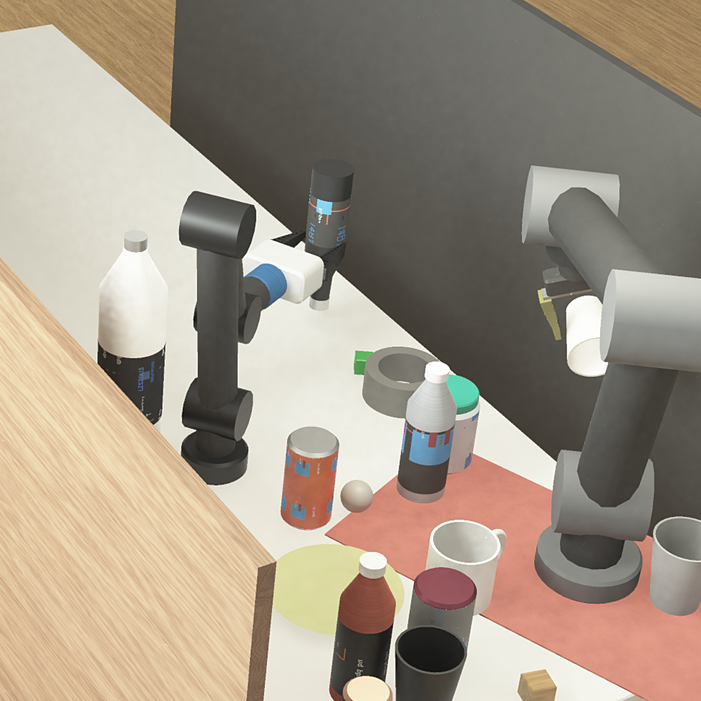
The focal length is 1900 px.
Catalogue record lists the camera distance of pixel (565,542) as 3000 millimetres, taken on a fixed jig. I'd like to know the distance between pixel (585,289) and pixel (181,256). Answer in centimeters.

92 centimetres.

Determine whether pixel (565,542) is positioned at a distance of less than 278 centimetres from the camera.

No.

